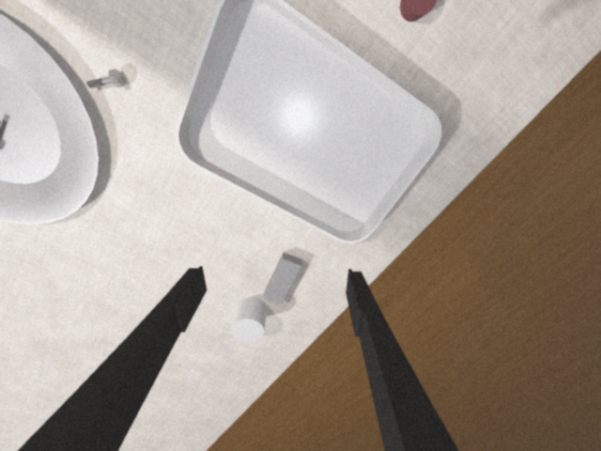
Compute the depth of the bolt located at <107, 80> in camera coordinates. About 29.6 cm.
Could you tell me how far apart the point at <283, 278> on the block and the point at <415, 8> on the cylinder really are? About 38.2 cm.
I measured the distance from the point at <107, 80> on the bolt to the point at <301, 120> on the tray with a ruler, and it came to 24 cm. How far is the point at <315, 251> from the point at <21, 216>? About 44.7 cm.
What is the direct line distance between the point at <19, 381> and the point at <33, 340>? About 15.4 cm.
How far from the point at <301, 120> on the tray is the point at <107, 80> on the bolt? 24 cm.
